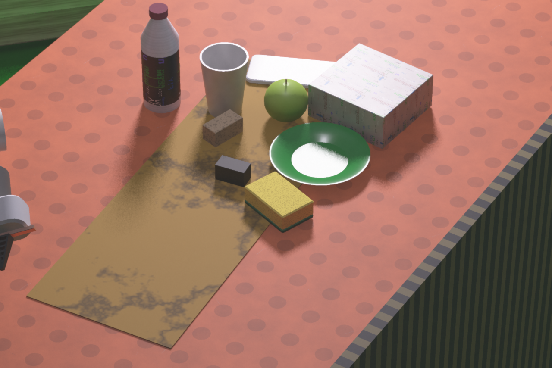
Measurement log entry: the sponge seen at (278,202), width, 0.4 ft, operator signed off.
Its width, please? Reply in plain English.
Width-wise, the sponge seen at (278,202) comes in at 0.4 ft.
